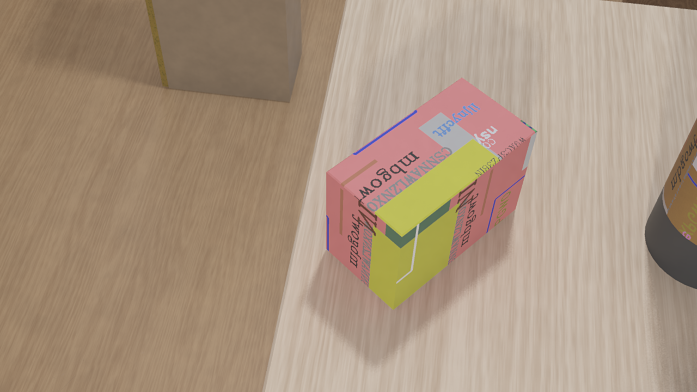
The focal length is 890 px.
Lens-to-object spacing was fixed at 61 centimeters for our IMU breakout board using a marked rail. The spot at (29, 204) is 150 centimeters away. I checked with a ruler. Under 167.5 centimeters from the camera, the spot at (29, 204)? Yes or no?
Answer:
yes
